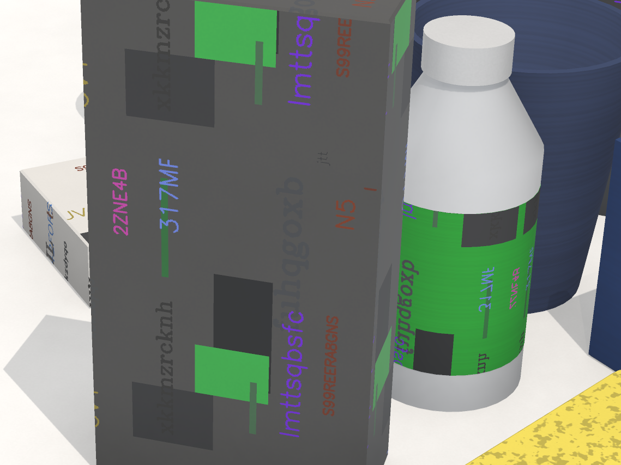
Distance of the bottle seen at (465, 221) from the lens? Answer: 56.1 cm
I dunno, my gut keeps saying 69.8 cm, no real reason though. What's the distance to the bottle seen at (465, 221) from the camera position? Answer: 56.1 cm
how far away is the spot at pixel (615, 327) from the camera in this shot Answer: 61.6 cm
